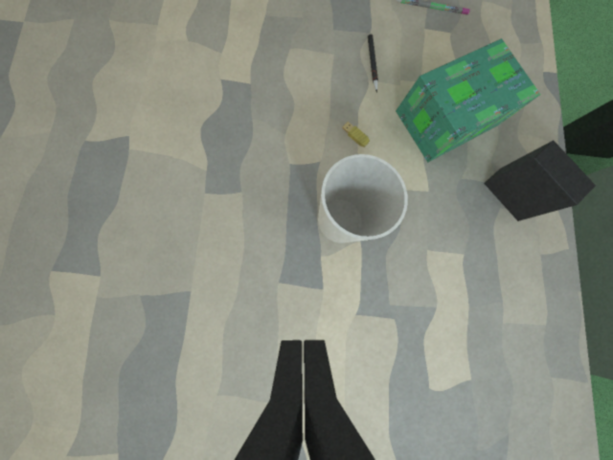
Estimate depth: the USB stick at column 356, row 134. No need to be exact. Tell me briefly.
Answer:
Maybe 0.43 metres.
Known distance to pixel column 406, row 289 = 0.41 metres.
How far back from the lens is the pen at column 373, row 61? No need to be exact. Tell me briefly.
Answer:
Depth: 0.46 metres.
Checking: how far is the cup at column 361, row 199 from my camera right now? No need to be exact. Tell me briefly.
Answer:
Depth: 0.4 metres.
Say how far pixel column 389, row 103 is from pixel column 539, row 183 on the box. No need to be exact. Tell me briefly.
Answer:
0.23 metres
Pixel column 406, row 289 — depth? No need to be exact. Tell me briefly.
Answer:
It's 0.41 metres away.
